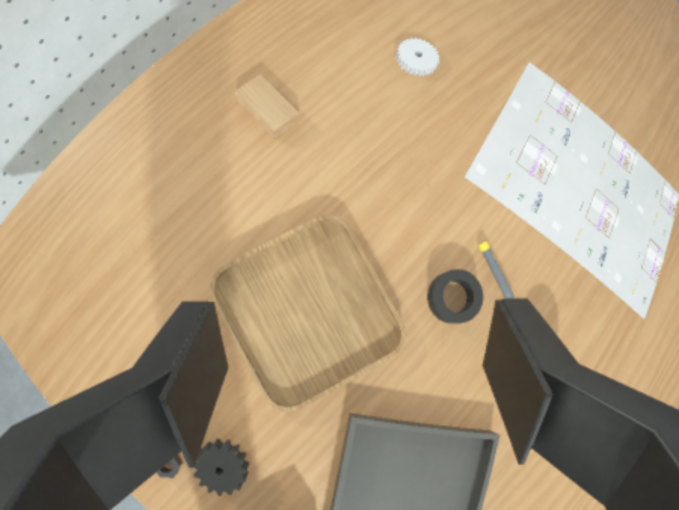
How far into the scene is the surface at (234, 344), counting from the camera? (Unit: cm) approx. 36 centimeters
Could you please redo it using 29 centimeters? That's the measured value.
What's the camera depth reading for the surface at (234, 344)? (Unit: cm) 29 centimeters
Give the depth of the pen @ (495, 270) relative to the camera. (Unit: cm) approx. 32 centimeters
